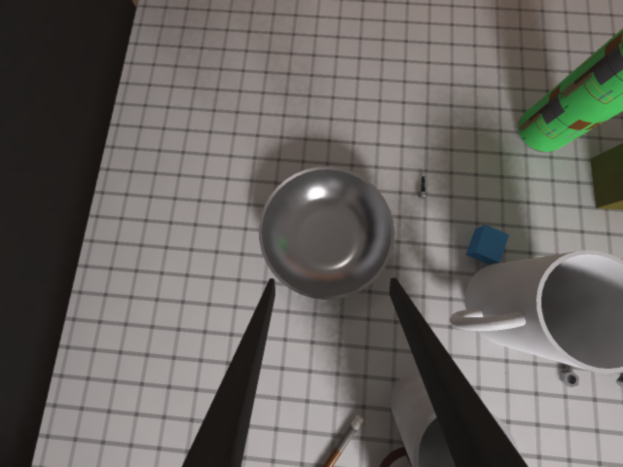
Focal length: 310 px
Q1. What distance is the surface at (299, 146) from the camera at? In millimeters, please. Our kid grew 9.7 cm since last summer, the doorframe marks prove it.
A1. 343mm from the camera.

